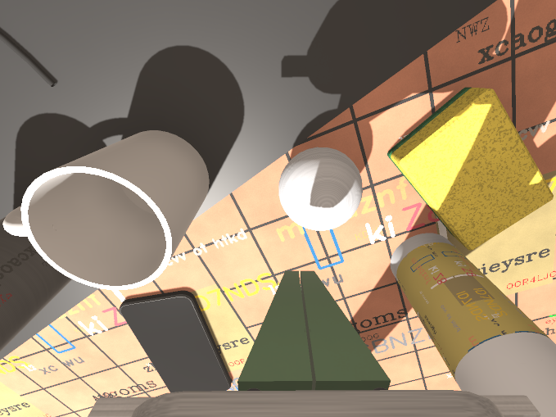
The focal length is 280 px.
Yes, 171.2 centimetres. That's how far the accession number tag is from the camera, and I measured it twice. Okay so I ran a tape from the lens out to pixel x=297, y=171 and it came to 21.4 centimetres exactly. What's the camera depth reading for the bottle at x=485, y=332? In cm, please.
19.3
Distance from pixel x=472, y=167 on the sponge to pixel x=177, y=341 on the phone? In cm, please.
38.7
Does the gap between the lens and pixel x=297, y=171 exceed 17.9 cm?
yes
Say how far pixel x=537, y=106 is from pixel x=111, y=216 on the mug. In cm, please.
39.4
